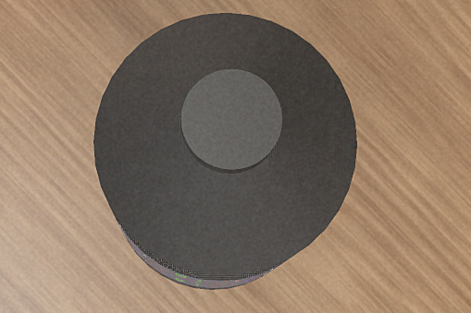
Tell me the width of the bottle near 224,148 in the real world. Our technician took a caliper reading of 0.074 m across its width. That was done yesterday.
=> 0.074 m.
